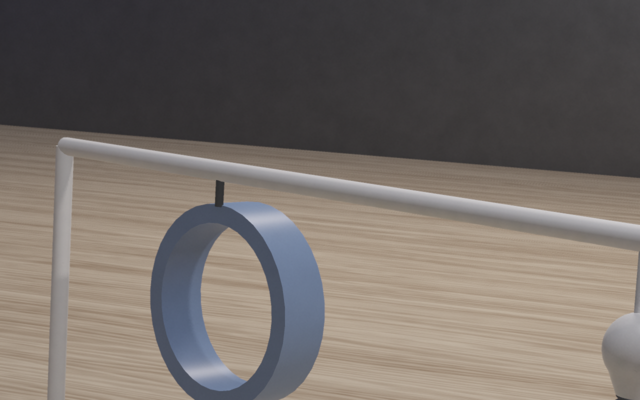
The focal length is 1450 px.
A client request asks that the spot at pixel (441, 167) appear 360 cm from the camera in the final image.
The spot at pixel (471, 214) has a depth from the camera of 53.8 cm.
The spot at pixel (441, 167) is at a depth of 337.1 cm.
